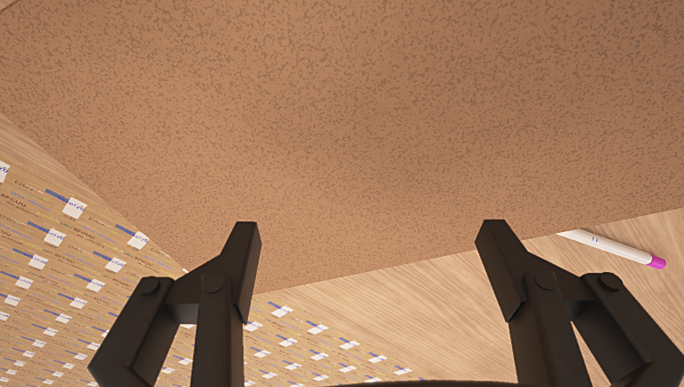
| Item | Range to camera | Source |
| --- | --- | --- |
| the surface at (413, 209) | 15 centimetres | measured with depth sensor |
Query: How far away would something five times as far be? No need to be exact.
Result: That comes to 75 centimetres.
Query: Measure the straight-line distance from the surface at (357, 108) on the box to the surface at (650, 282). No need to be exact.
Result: Straight line: 28 centimetres.
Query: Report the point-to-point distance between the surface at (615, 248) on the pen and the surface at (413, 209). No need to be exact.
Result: It comes to 16 centimetres.
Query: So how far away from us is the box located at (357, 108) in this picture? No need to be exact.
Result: 12 centimetres from the camera.
